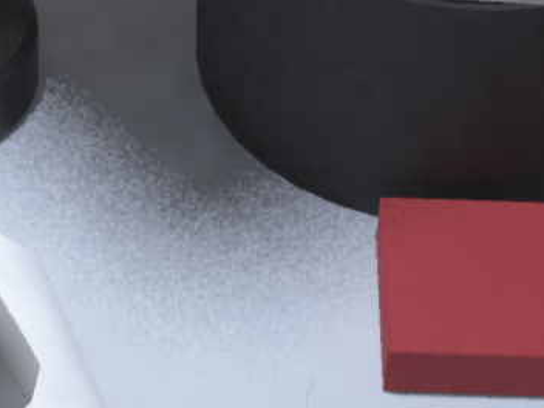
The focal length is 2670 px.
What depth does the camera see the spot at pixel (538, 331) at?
96.8 centimetres
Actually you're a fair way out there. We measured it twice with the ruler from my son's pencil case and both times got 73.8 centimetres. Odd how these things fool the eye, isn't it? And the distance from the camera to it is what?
73.8 centimetres
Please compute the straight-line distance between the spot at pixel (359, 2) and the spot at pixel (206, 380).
11.3 centimetres
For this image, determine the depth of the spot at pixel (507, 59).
73.8 centimetres
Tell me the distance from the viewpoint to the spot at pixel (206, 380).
74.1 centimetres
